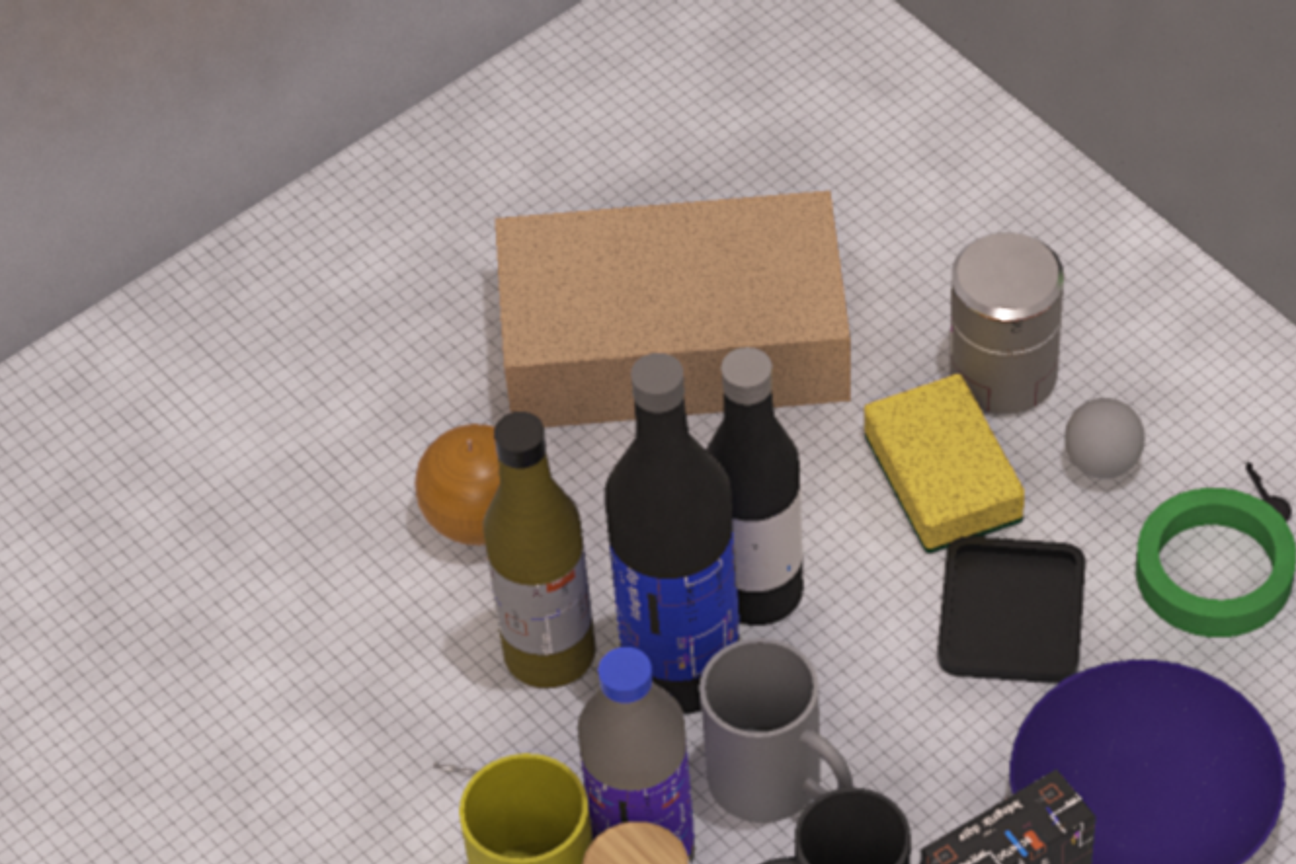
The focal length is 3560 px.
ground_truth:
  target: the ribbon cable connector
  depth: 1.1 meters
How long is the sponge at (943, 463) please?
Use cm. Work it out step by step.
Distance ≈ 234.2 cm
Edges: (905, 390), (982, 535)
Apparent size = √((982 − 905)² + (535 − 390)²) = 164 px
True size = distance × apparent size ÷ focal length = 234.2 × 164 ÷ 3560 = 10.8 cm
